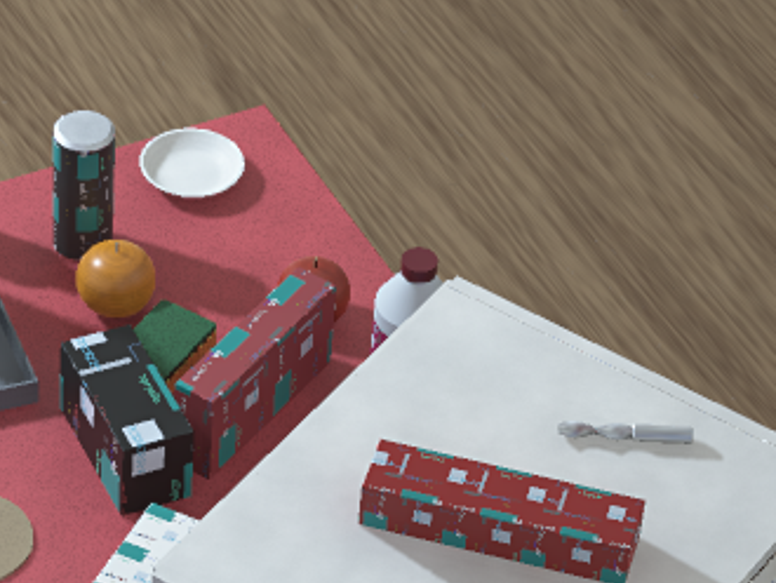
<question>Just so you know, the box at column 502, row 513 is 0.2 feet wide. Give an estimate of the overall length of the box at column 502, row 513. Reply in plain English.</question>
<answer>0.6 feet end to end.</answer>
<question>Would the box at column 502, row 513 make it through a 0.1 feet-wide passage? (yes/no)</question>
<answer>No</answer>
